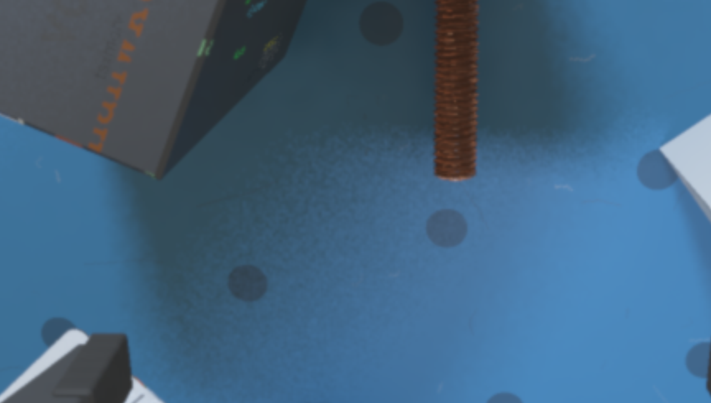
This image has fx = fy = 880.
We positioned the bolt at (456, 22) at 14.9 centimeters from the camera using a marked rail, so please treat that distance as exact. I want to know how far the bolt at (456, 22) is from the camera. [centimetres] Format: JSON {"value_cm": 14.9}
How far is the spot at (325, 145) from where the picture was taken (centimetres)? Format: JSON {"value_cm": 17.1}
